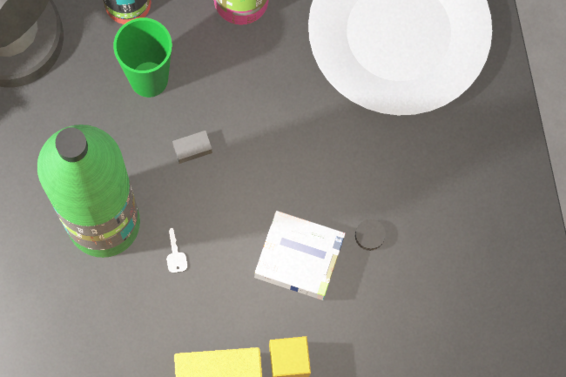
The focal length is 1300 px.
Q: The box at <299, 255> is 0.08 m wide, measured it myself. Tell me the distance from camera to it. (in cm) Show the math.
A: True size ~ 8.0 cm, as given
Edge pixels: (264, 243), (334, 266)
Size in pixels = sqrt((334 - 264)**2 + (266 - 243)**2) = 74 px
Depth = focal length * true size / size in pixels = 1300 * 8.0 / 74 = 140.5 cm
